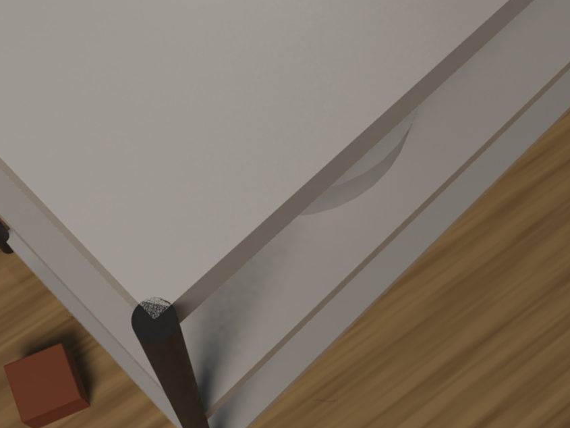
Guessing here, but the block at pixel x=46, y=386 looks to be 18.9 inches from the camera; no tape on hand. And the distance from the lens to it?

About 17.5 inches.

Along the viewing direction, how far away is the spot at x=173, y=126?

About 7.3 inches.

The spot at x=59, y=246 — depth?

About 12.9 inches.

